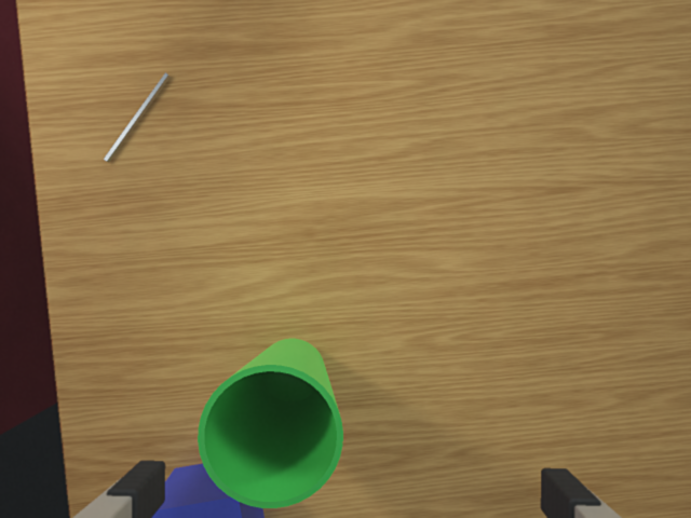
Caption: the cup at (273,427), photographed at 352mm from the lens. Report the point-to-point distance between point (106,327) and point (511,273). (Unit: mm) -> 348
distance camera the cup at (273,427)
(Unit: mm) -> 352
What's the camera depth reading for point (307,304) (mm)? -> 405
